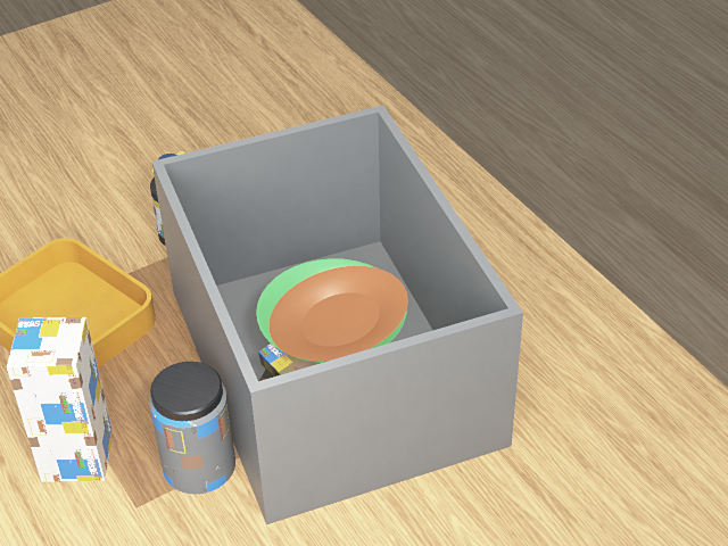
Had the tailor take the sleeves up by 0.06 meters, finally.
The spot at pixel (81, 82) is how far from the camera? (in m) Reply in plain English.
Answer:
The spot at pixel (81, 82) is at a depth of 2.09 meters.
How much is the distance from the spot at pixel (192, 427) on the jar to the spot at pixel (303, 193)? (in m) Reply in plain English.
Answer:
Going straight from the spot at pixel (192, 427) on the jar to the spot at pixel (303, 193) covers 0.4 meters.
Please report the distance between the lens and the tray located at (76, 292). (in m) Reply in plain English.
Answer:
The camera sees the tray located at (76, 292) at a depth of 1.73 meters.
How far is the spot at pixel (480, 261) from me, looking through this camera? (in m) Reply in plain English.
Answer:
The spot at pixel (480, 261) has a depth from the camera of 1.44 meters.
